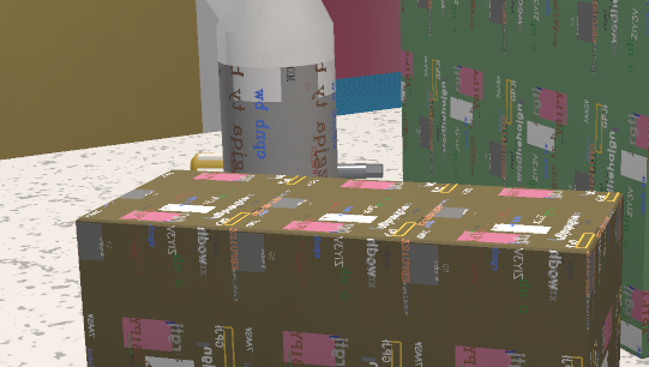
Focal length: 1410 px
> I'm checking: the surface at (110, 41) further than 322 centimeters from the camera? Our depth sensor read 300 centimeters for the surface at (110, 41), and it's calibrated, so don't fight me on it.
no
